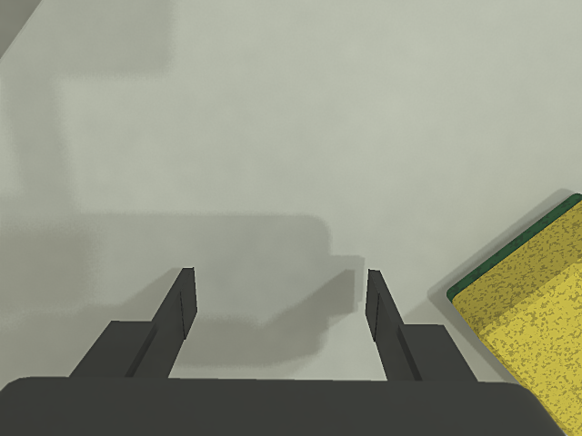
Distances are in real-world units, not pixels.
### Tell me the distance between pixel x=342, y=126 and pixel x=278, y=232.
Between pixel x=342, y=126 and pixel x=278, y=232, the distance is 5.2 centimetres.

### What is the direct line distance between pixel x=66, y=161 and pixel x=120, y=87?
The straight-line distance between pixel x=66, y=161 and pixel x=120, y=87 is 3.8 centimetres.

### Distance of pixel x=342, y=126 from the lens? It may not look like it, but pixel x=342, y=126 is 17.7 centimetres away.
The range from the camera to pixel x=342, y=126 is 17.7 centimetres.

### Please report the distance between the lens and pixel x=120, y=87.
The range from the camera to pixel x=120, y=87 is 17.2 centimetres.

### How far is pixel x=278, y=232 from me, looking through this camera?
The distance between the lens and pixel x=278, y=232 is 19.1 centimetres.

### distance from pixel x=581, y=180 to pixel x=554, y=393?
Measured in 3D, the distance from pixel x=581, y=180 to pixel x=554, y=393 is 9.4 centimetres.

